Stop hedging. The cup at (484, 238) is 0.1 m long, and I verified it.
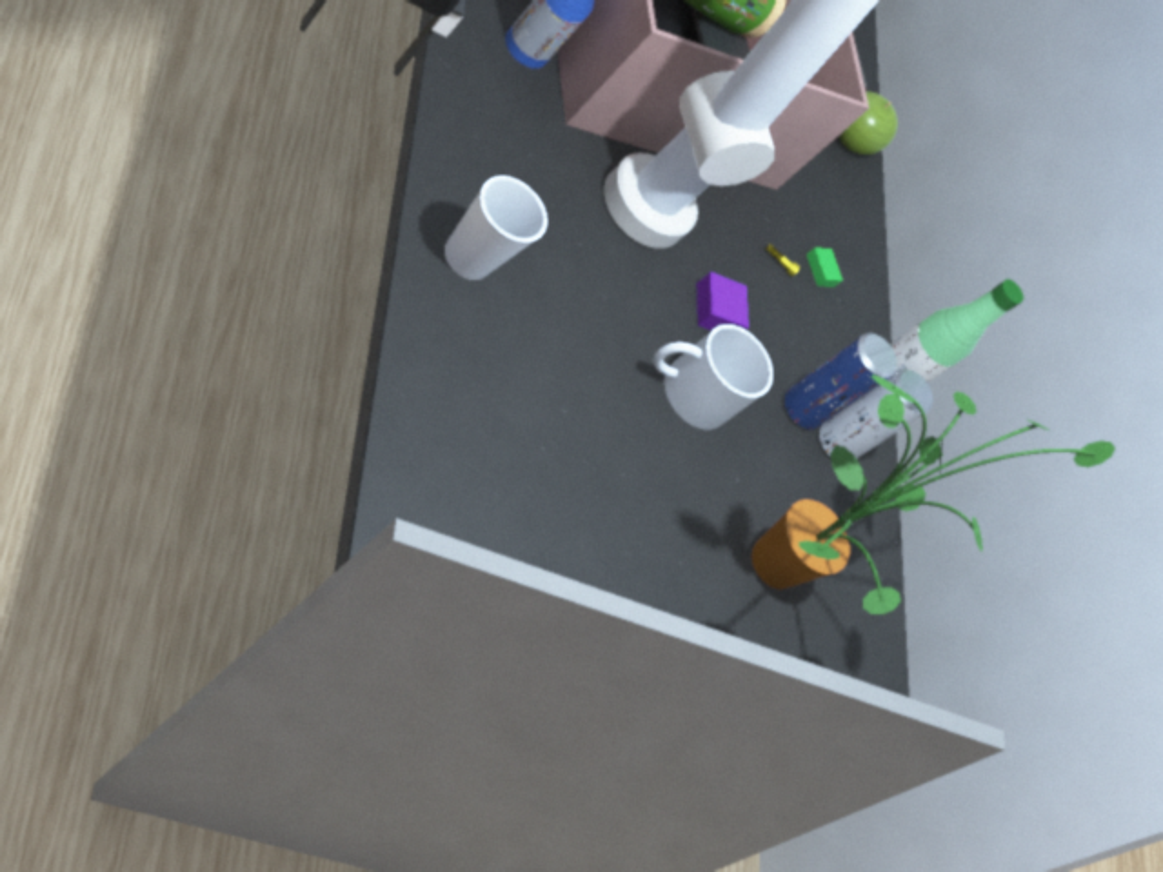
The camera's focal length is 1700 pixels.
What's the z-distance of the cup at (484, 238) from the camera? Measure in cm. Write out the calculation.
True span ≈ 10.0 cm (as stated)
Opposite edges: (453, 269), (531, 191)
Span in the image = √((531 - 453)² + (269 - 191)²) = 110 px
Distance from the camera = focal length · true span / span in the image = 1700 · 10.0 / 110 = 154.5 cm
